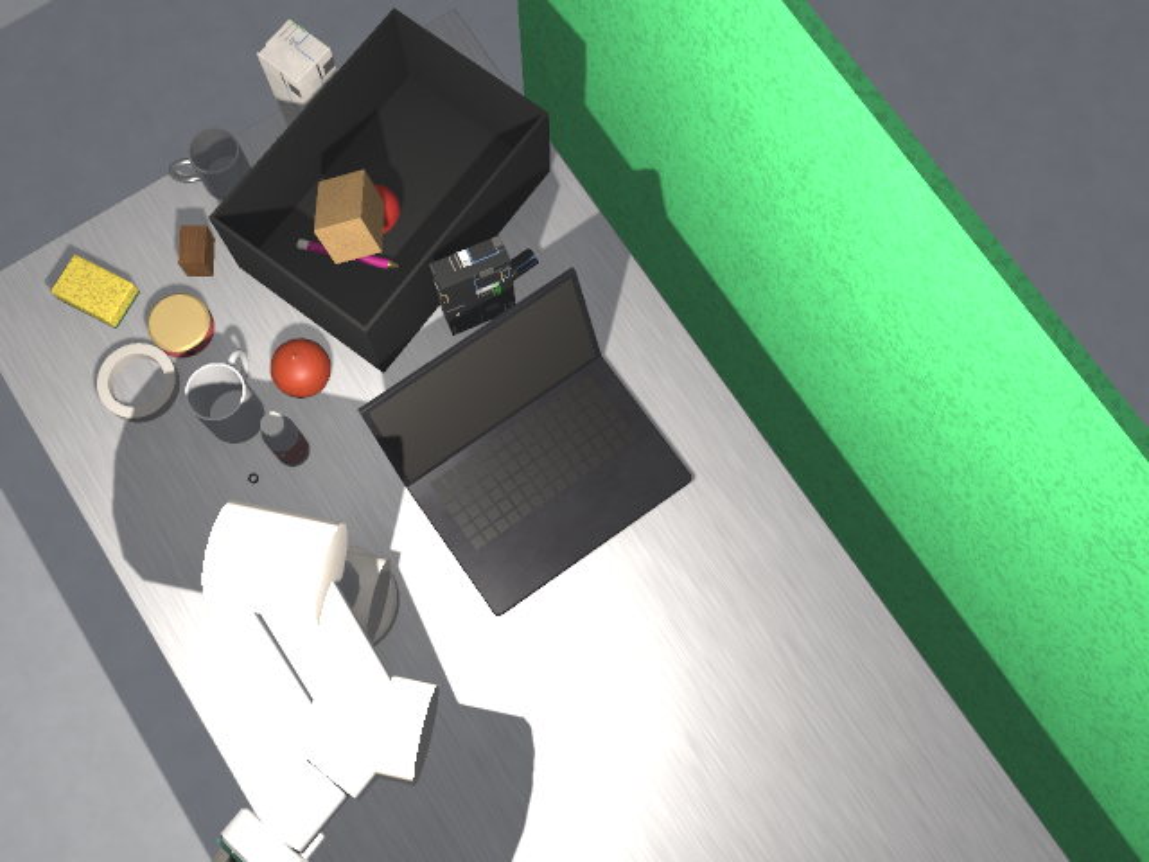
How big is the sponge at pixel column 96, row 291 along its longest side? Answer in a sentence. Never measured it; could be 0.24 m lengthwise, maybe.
The overall length of the sponge at pixel column 96, row 291 works out to 0.1 m.

